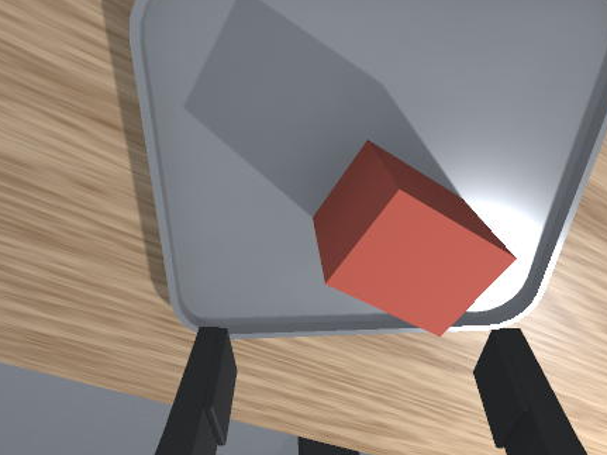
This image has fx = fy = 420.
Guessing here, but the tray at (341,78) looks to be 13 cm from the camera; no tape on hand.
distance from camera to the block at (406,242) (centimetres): 16.1
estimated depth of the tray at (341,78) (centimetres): 18.1
